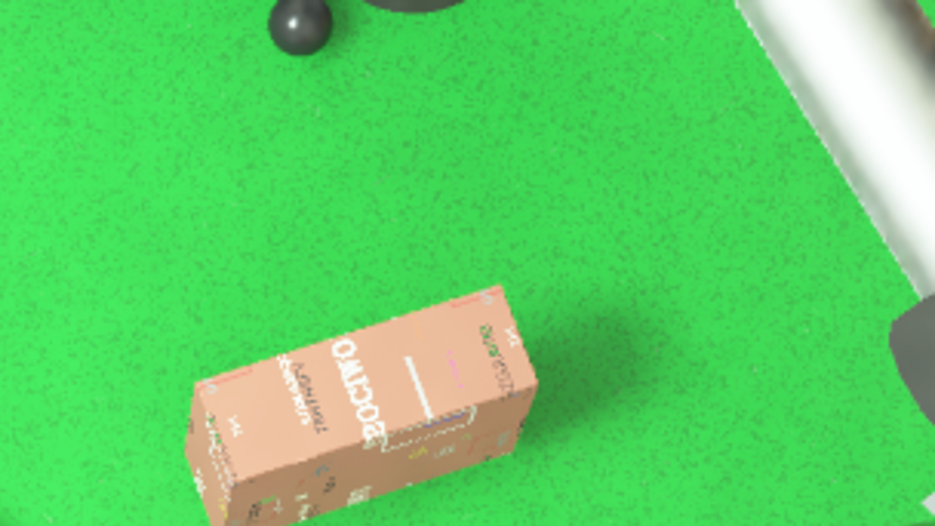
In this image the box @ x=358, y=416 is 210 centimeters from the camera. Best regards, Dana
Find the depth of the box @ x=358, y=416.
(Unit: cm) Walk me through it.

Depth = 210.0 cm (given)
There's nothing to calculate: the depth is 210.0 cm.
